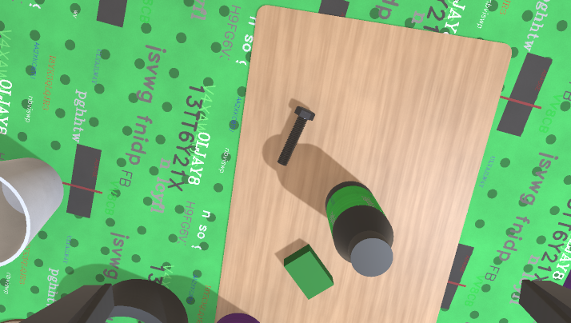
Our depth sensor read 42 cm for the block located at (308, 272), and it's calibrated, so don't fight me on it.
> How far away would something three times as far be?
126 cm.
